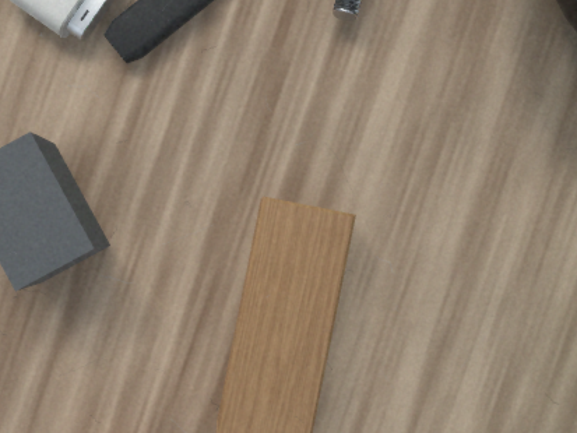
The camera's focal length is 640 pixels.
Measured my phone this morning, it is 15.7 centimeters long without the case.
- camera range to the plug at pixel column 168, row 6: 23.6 centimeters
